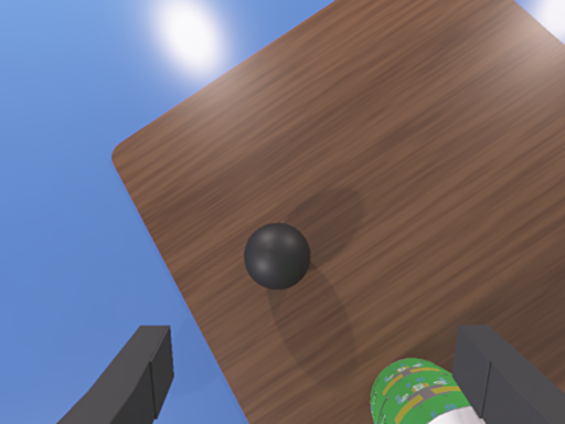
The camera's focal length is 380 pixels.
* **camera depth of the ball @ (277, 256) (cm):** 22.3
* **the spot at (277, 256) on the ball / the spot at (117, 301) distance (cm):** 13.6
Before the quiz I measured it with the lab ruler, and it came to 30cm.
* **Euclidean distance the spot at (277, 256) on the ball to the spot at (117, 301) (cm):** 30
